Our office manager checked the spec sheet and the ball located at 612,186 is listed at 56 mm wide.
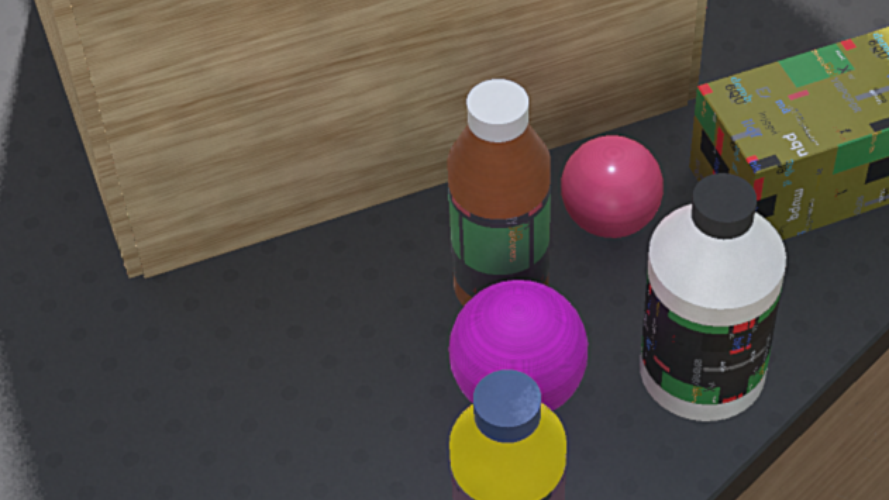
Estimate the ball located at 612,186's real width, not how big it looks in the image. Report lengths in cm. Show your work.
Actual size ≈ 5.6 cm (from the question)
No estimate is needed, so the answer is 5.6 cm.
